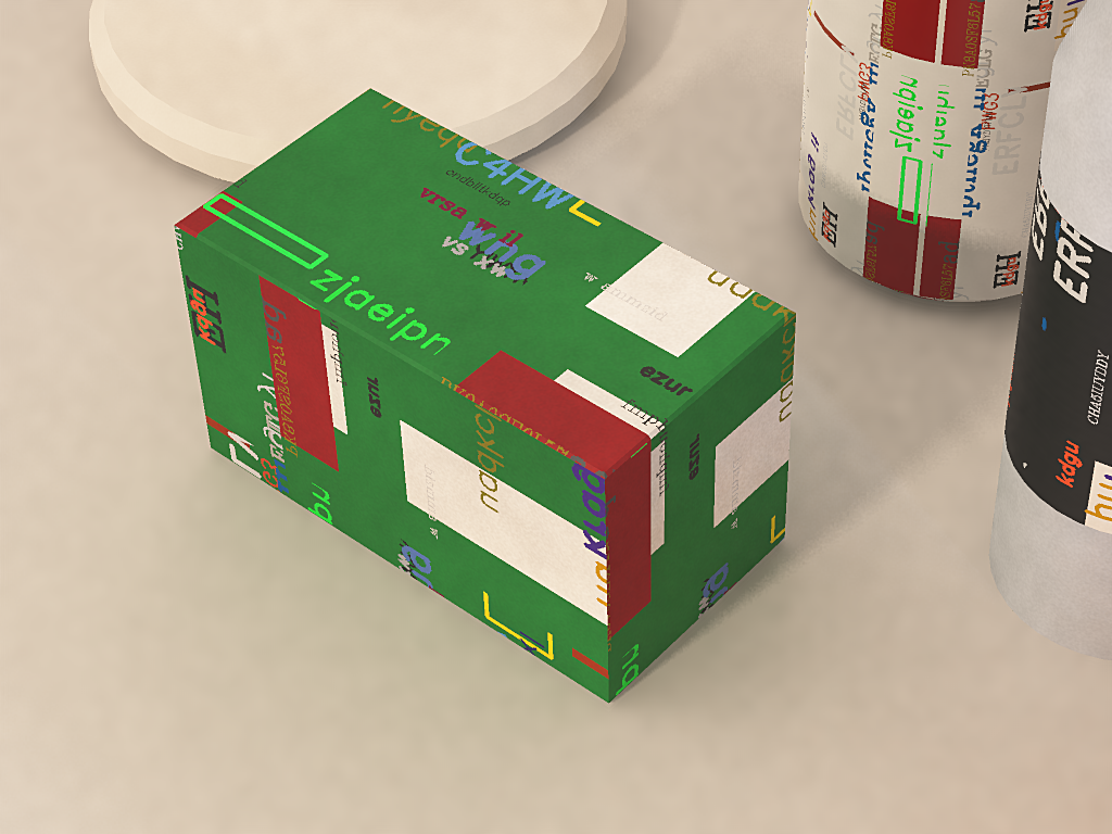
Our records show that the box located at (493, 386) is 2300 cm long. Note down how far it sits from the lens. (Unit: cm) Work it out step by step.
2300 cm can't be right, so I'll go by the picture.
Actual size: about 15.0 cm
Edges: (216, 196), (769, 551)
Size in pixels = sqrt((769 - 216)^2 + (551 - 196)^2) = 657 px
Focal length: about 2660 px
Distance = focal length * actual size / size in pixels = 2660 * 15.0 / 657 = 60.7 cm
